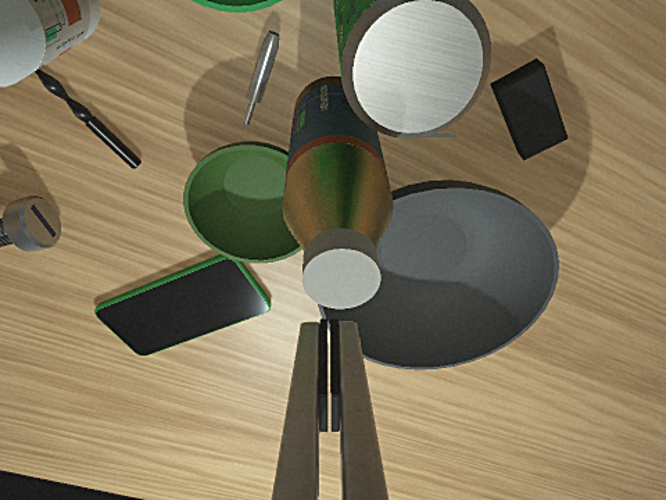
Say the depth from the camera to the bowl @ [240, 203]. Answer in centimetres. Estimated at 34.8 centimetres.
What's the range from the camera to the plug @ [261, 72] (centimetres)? Approximately 28.7 centimetres.
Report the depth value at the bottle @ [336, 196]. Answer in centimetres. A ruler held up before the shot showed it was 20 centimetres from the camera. The stated value is 20 centimetres.
